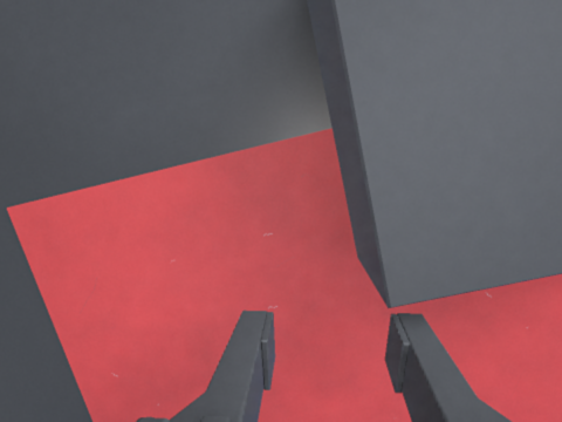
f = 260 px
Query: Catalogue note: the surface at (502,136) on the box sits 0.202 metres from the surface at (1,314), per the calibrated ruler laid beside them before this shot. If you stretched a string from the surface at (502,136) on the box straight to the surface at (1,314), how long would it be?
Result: 0.202 metres
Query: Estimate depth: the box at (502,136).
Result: 0.056 metres
